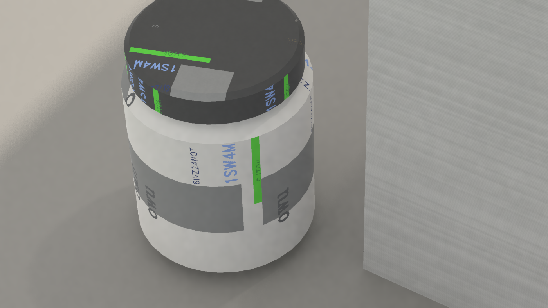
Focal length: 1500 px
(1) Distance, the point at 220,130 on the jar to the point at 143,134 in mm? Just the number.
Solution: 32
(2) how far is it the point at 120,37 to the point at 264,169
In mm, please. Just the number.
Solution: 170
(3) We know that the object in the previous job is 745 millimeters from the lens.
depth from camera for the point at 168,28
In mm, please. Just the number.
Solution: 547
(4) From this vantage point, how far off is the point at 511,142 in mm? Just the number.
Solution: 499
